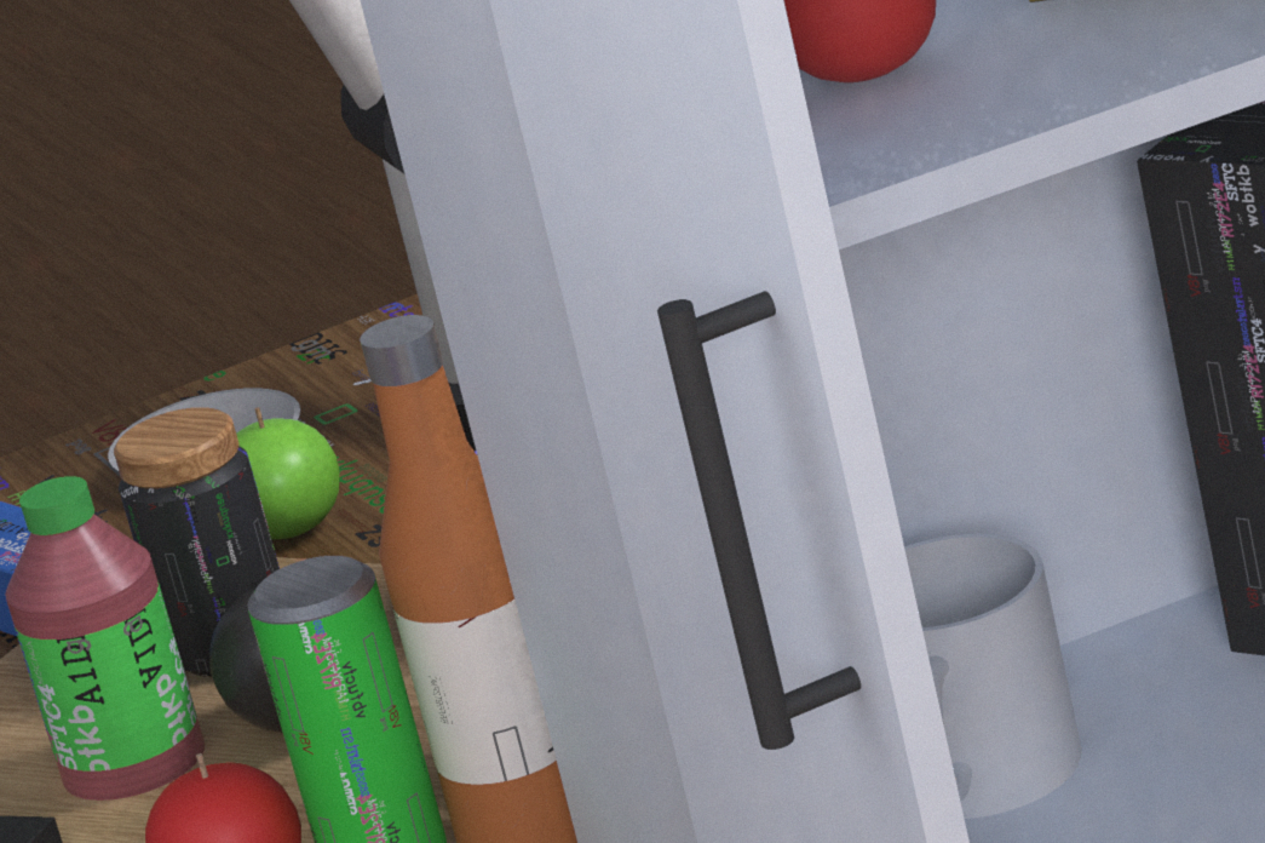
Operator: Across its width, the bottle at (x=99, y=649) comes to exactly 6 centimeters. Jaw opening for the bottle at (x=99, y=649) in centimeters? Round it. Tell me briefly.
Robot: Using the given value, 6 centimeters.
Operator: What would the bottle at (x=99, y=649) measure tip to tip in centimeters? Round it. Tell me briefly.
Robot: 13 centimeters.
